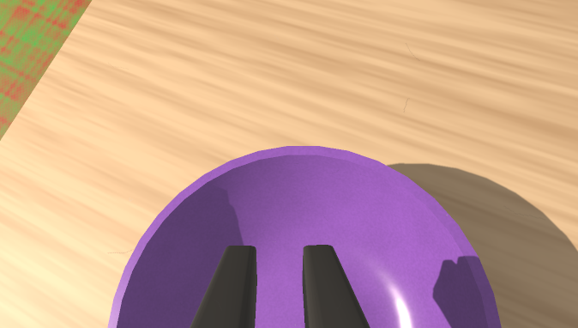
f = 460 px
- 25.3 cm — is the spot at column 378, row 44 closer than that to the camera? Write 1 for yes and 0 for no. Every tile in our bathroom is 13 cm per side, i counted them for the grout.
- 1
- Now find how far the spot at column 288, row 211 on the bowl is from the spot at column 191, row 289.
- 4.1 cm
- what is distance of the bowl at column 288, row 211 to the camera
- 15.4 cm
